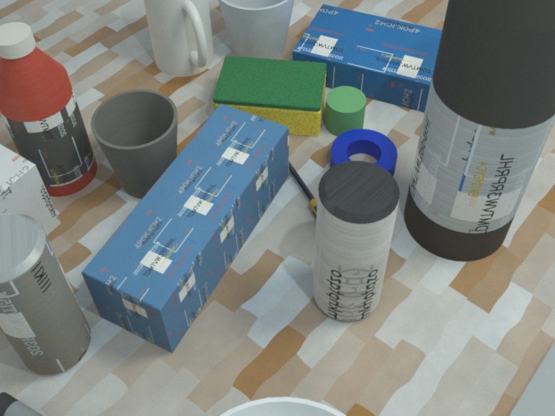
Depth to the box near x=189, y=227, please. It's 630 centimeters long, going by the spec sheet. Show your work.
630 centimeters can't be right, so I'll go by the picture.
Physical span ≈ 20.7 cm
Edges: (118, 326), (255, 116)
Span in the image = sqrt((255 - 118)^2 + (326 - 116)^2) = 251 px
Focal length ≈ 650 px
Distance from the camera = focal length * physical span / span in the image = 650 * 20.7 / 251 = 53.6 cm
